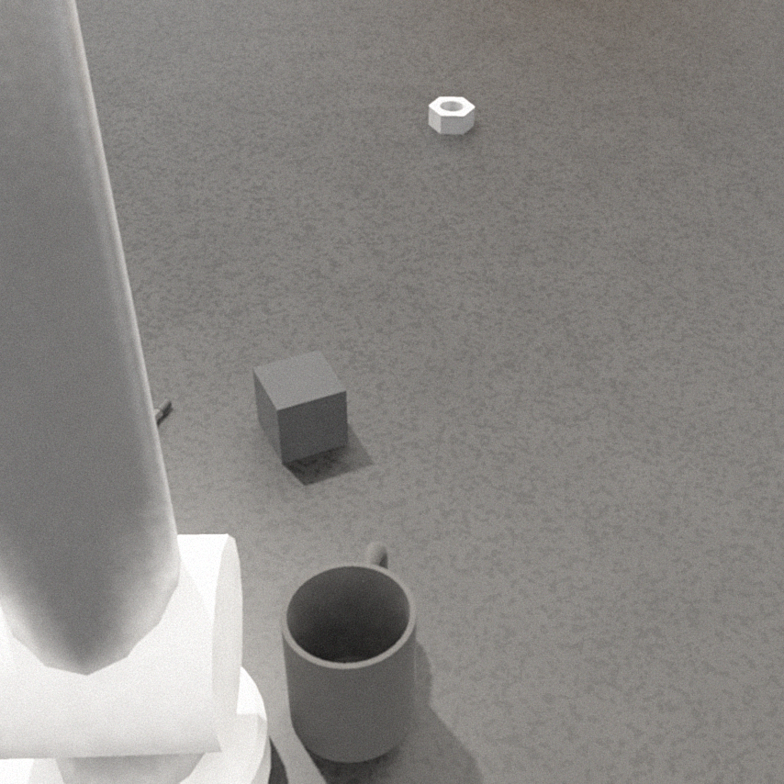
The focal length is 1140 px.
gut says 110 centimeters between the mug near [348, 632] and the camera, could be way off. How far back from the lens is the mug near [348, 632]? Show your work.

Physical span ≈ 10.1 cm
Edge pixels: (342, 562), (363, 760)
Apparent span = √((363 − 342)² + (760 − 562)²) = 199 px
Depth = focal length × physical span ÷ apparent span = 1140 × 10.1 ÷ 199 = 57.9 cm
